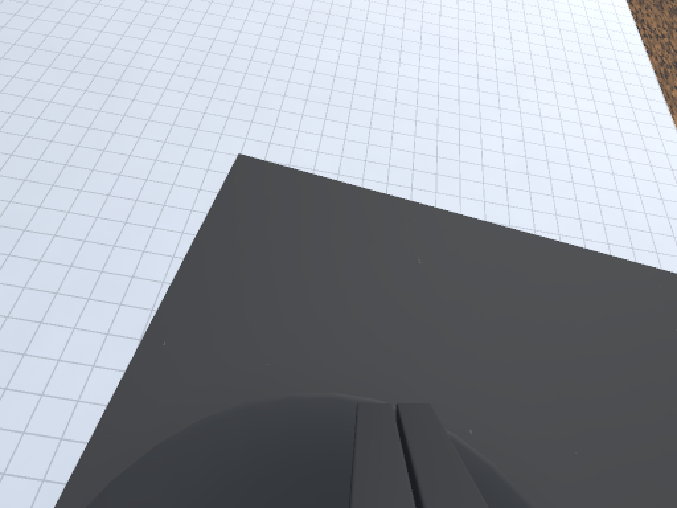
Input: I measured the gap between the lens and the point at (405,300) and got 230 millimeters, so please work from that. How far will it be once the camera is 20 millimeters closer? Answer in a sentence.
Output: It works out to 210 millimeters.
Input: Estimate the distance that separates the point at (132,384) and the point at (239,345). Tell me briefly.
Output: 47 millimeters
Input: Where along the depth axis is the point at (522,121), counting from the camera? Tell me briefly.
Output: 319 millimeters from the camera.
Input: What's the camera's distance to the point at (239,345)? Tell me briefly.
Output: Depth: 207 millimeters.
